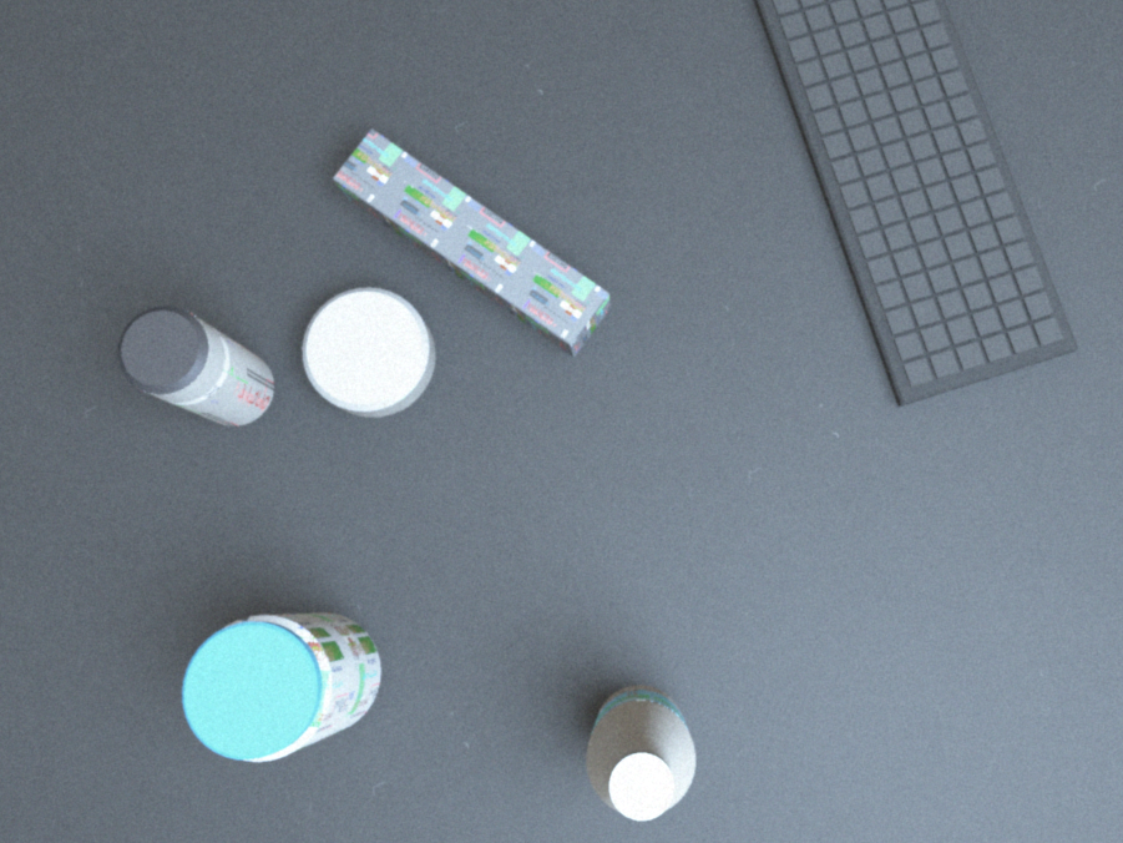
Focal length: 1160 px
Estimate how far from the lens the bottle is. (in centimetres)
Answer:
55
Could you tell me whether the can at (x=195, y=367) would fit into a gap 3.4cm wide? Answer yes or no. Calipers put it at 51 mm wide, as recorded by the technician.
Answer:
no
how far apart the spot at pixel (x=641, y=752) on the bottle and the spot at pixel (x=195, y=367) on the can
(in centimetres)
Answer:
34.4
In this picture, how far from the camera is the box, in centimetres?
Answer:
78.2
